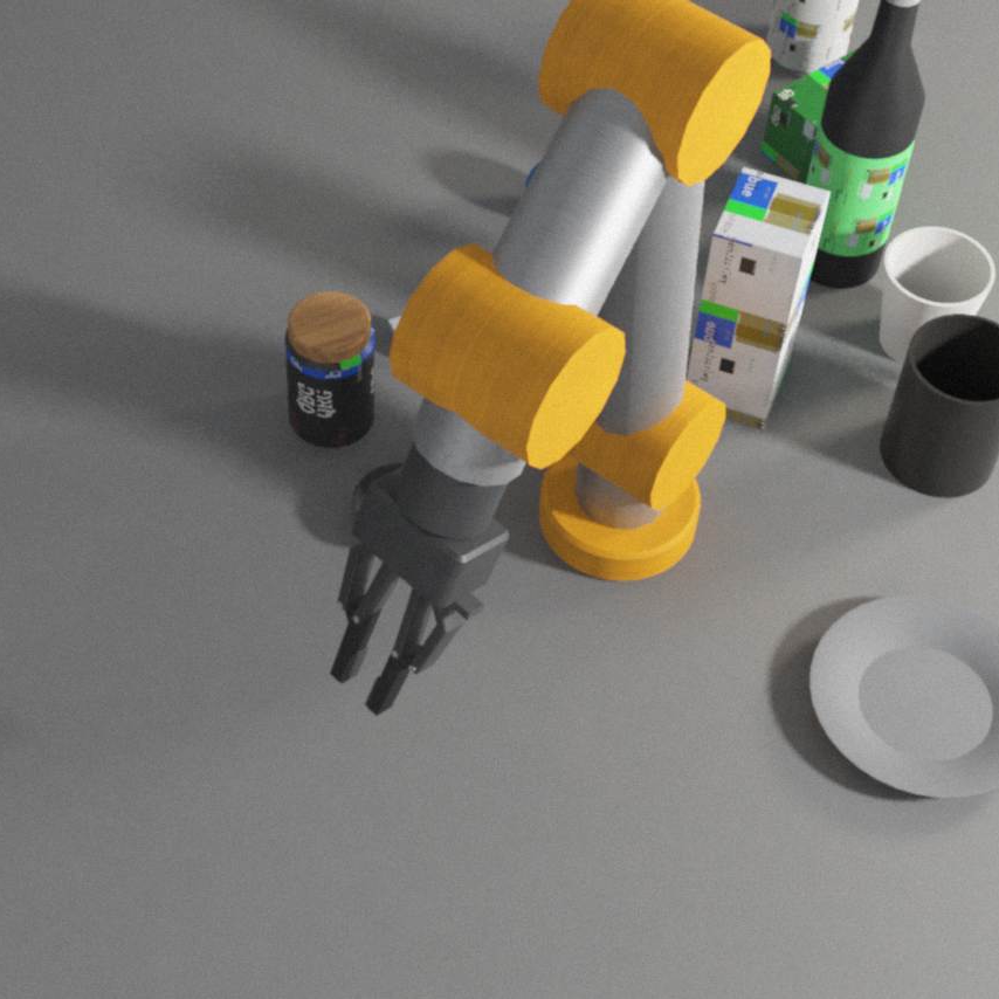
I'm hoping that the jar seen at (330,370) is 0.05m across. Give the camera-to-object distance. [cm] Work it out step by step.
Physical size ≈ 6.6 cm
Edges: (287, 369), (373, 369)
Apparent size = 373 - 287 = 86 px
Focal length ≈ 2090 px
Distance = focal length * physical size / apparent size = 2090 * 6.6 / 86 = 160.4 cm
